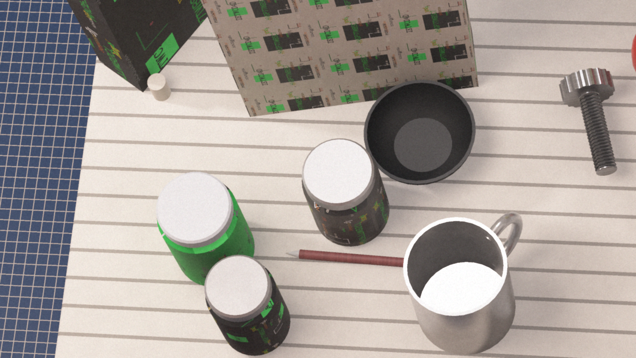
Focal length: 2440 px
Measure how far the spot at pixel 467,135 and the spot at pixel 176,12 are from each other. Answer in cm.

29 cm

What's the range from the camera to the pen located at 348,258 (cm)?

219 cm

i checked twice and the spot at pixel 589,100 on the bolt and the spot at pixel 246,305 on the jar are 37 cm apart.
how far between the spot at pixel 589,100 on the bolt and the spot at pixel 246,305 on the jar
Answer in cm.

37 cm

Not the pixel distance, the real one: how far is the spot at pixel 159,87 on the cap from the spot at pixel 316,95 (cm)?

15 cm

